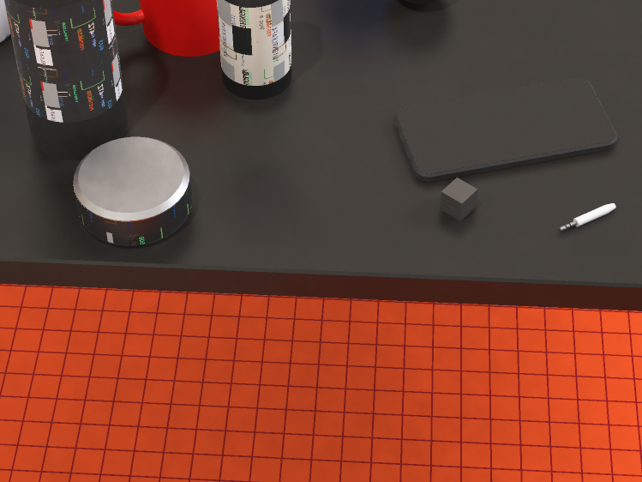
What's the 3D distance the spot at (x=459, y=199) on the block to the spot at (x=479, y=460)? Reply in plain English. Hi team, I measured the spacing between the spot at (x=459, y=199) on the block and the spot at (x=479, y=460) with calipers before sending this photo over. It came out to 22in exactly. Going straight from the spot at (x=459, y=199) on the block to the spot at (x=479, y=460) covers 22in.
